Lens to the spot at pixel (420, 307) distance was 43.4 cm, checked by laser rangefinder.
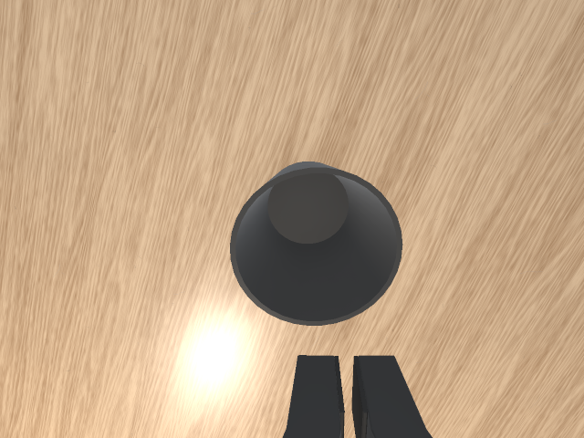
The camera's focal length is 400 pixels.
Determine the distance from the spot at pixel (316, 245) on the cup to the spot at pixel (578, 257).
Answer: 27.5 cm
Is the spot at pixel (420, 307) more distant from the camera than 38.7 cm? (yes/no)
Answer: yes
